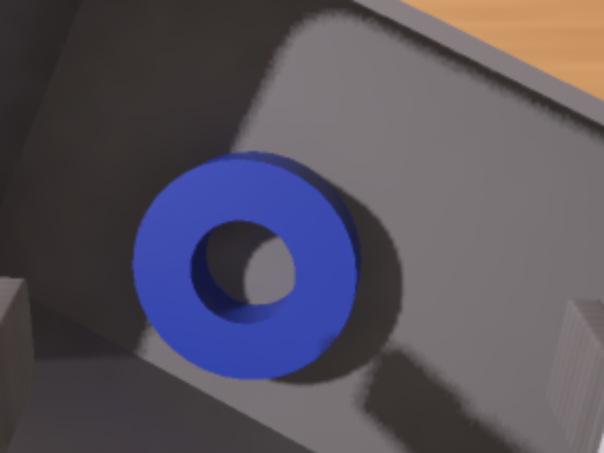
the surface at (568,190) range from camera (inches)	9.6
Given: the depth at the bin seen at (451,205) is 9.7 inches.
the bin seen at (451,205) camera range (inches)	9.7
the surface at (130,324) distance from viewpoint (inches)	10.6
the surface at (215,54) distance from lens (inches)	9.7
